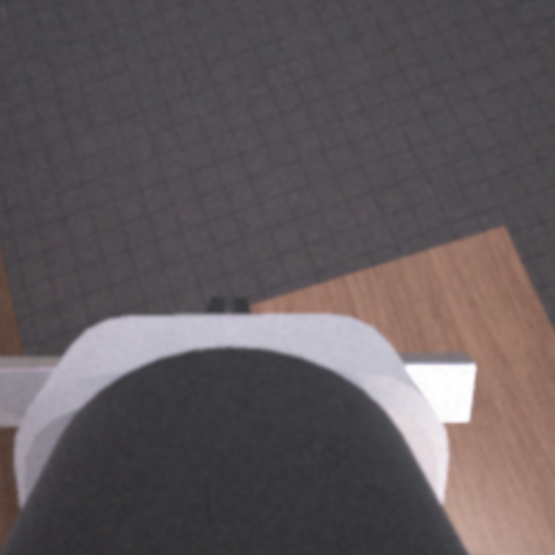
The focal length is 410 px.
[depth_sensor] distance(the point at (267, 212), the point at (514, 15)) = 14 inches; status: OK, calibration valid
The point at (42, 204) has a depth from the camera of 16 inches.
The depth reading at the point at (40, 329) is 16 inches.
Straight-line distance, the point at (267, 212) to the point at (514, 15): 14 inches.
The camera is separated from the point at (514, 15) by 17 inches.
